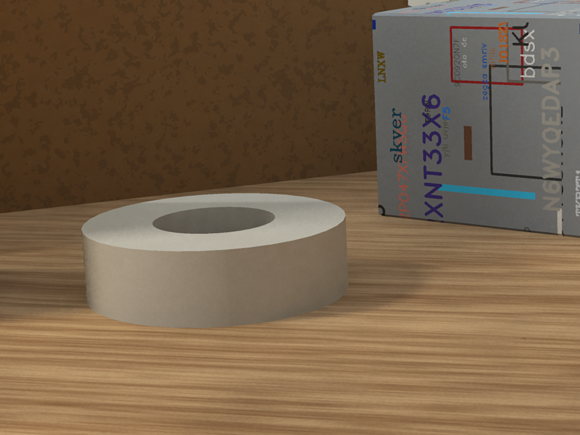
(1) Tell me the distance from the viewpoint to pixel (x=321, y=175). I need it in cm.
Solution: 54.5 cm
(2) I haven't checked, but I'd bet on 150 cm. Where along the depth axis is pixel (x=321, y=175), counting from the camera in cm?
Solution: 54.5 cm
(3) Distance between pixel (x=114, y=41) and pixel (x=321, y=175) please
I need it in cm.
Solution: 9.1 cm
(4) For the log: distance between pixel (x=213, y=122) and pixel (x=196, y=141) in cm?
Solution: 0.9 cm
